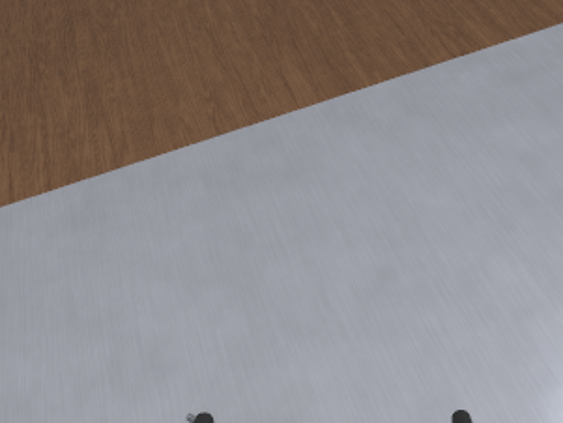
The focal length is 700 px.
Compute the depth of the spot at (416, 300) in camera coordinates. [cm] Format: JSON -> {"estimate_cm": 59.3}
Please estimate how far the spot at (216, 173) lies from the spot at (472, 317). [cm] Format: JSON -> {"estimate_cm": 31.8}
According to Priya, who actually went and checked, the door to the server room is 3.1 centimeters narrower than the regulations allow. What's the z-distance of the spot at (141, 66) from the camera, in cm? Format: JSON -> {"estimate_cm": 262.2}
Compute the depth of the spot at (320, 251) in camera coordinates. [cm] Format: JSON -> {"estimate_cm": 65}
